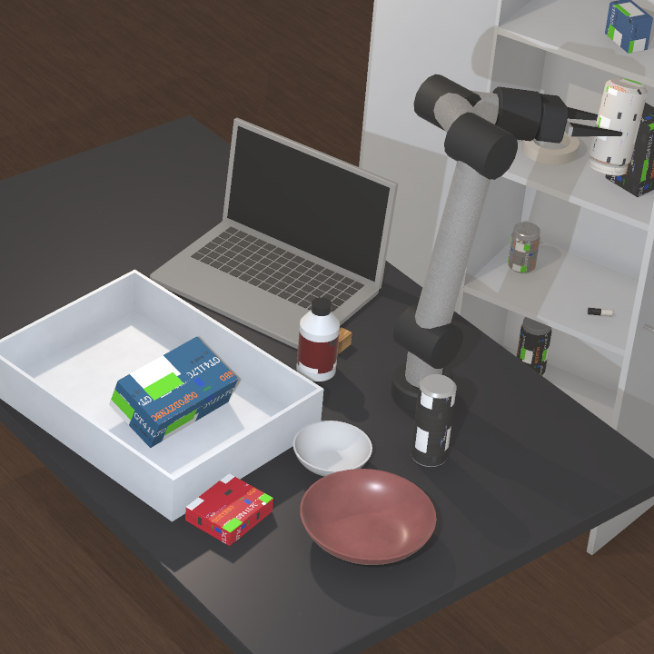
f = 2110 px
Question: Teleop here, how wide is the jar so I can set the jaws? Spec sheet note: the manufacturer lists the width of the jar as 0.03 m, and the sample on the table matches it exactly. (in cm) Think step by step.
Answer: Real span = 3.0 cm (as stated)
No estimate is needed, so the answer is 3.0 cm.
